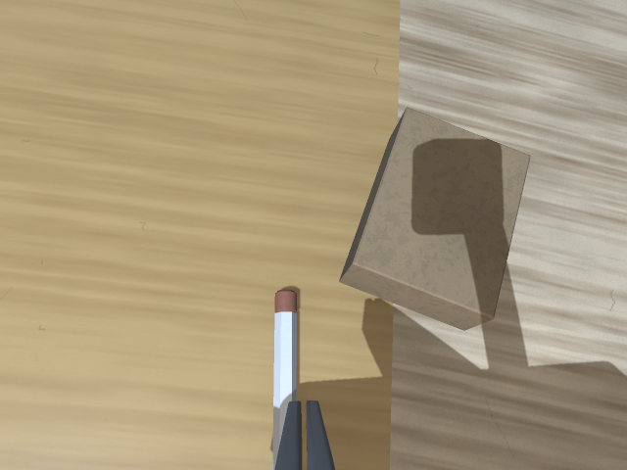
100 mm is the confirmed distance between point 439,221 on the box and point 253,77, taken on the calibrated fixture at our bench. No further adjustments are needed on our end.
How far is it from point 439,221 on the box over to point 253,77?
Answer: 100 mm
